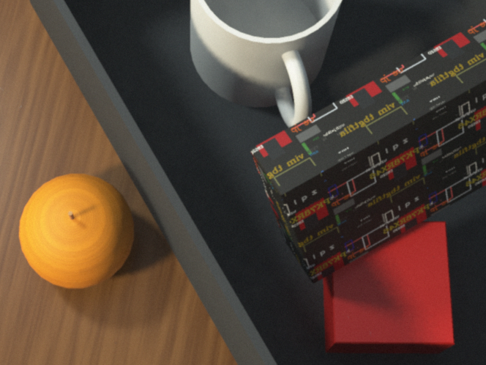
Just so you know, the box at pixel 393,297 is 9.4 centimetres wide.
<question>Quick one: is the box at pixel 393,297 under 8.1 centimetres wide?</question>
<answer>no</answer>
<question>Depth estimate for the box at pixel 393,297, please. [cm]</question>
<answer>81.3 centimetres</answer>
